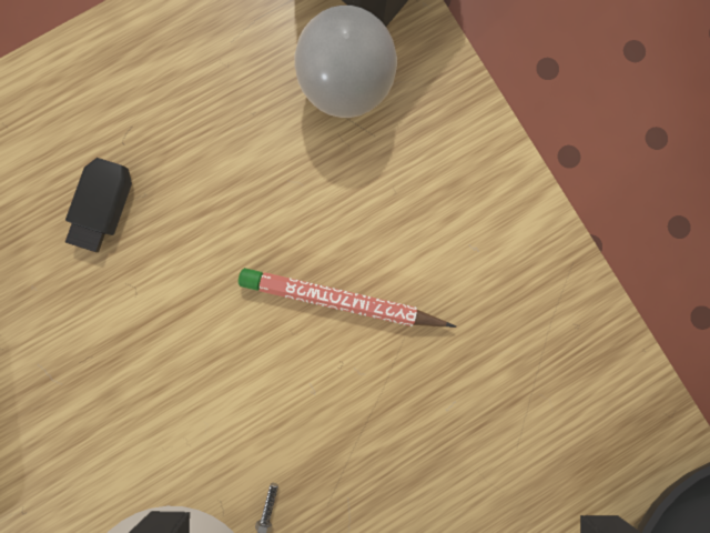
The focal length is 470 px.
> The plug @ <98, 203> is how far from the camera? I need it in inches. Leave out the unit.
7.9
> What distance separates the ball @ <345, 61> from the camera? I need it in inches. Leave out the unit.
6.9
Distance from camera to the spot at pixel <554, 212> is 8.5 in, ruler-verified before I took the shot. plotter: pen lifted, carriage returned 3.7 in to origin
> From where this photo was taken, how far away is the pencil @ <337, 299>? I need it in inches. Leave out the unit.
8
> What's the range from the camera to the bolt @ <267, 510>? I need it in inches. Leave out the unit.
7.9
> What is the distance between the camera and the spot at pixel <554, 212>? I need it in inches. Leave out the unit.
8.5
